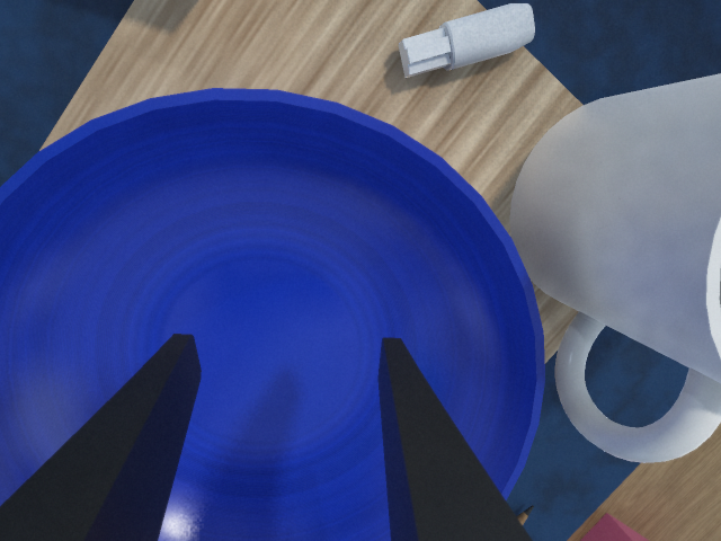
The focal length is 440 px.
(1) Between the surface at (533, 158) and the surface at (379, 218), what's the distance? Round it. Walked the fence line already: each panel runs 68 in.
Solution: 3 in
